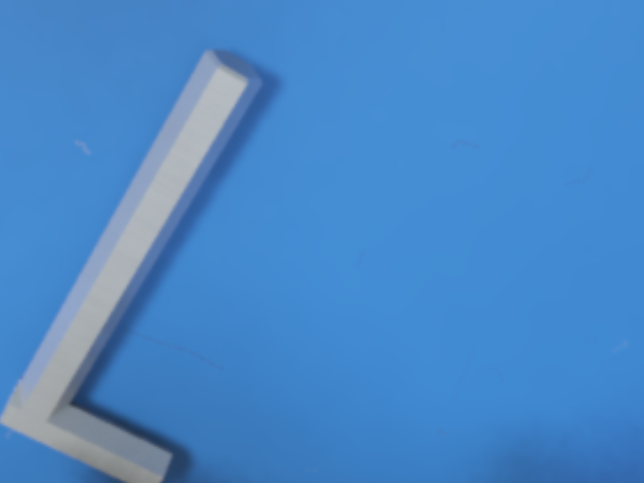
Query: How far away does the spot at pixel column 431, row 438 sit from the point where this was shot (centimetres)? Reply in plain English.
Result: Its depth is about 17.6 cm.
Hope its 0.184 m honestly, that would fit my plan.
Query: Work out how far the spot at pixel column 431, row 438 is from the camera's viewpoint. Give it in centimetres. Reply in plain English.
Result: Somewhere near 17.6 cm.
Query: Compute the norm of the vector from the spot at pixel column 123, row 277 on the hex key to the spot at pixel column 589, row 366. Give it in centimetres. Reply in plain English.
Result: Approximately 8 cm.
